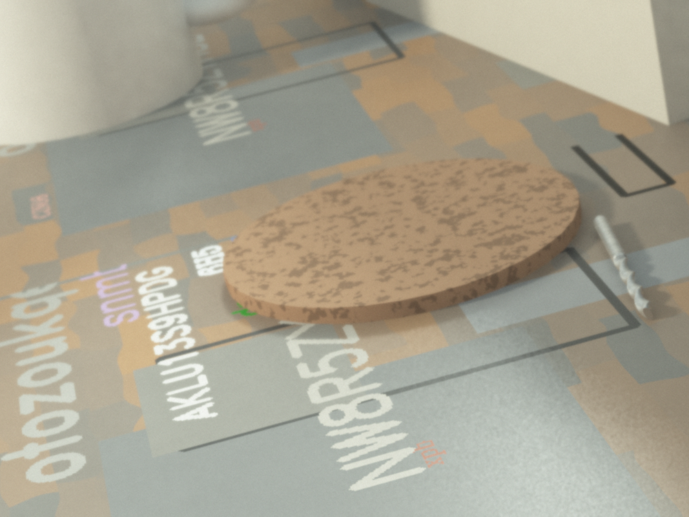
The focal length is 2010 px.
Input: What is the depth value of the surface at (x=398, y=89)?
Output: It's about 594 millimeters away.
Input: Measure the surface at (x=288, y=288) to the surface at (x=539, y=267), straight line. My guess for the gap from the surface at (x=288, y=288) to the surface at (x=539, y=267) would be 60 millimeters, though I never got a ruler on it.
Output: My estimate is 57 millimeters.
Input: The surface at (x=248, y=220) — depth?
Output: Looks like 519 millimeters.
